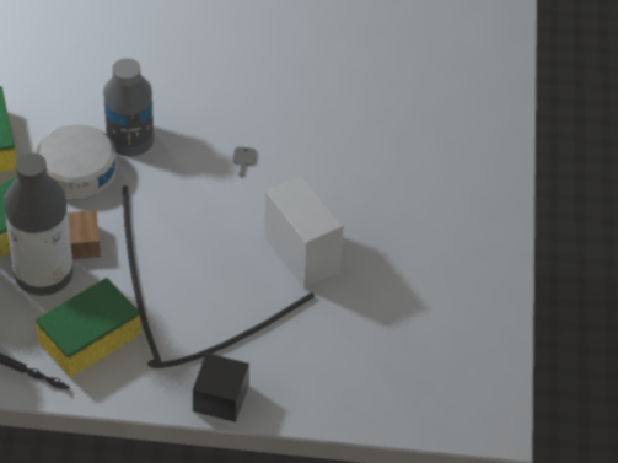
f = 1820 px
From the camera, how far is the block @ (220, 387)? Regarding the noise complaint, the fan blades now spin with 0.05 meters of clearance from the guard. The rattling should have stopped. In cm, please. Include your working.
Real size ~ 4.8 cm
Edge pixels: (195, 381), (244, 393)
Apparent size = sqrt((244 - 195)**2 + (393 - 381)**2) = 50 px
Depth = focal length * real size / apparent size = 1820 * 4.8 / 50 = 174.7 cm
